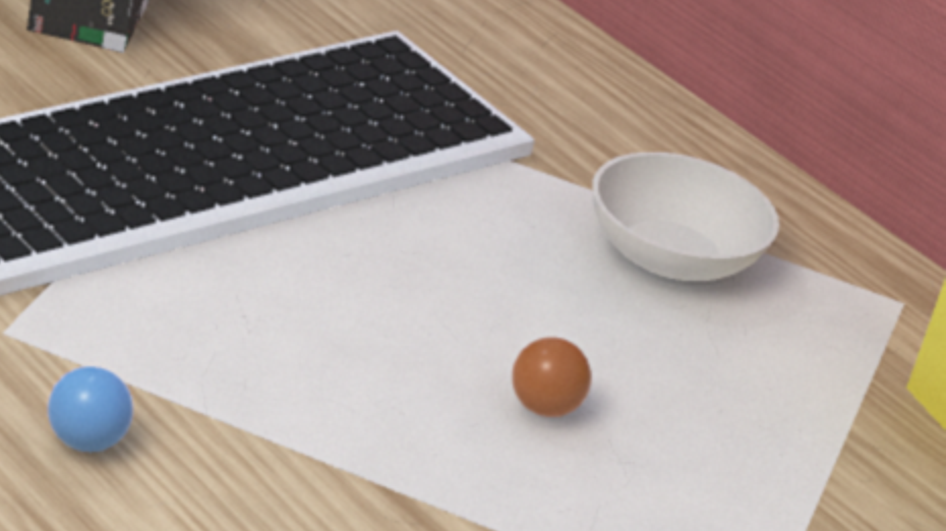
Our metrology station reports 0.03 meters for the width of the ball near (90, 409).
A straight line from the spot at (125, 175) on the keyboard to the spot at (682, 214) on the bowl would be 0.24 meters long.
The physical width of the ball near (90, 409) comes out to 0.03 meters.
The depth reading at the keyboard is 1.1 meters.
